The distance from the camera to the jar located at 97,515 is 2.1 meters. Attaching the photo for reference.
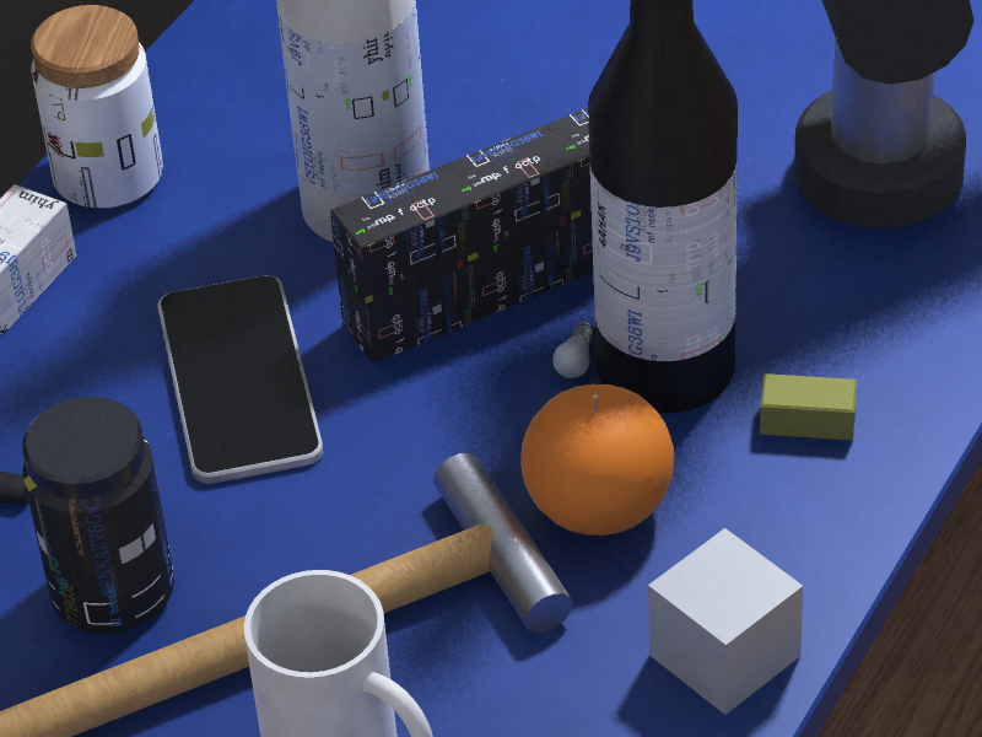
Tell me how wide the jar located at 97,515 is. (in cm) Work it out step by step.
Distance ≈ 210.0 cm, as given
Edges: (34, 527), (159, 502)
Span in the image = sqrt((159 - 34)^2 + (527 - 502)^2) = 127 px
Focal length ≈ 3130 px
Physical span = distance * span in the image / focal length = 210.0 * 127 / 3130 = 8.5 cm
